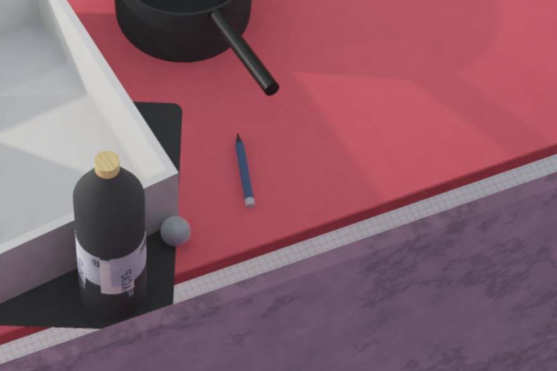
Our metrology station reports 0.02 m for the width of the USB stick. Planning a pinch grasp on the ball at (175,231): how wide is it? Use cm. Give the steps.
Distance: about 284.3 cm
Edges: (161, 231), (190, 231)
Size in the image = 190 - 161 = 29 px
Focal length: about 2150 px
Actual size = distance * size in the image / focal length = 284.3 * 29 / 2150 = 3.8 cm
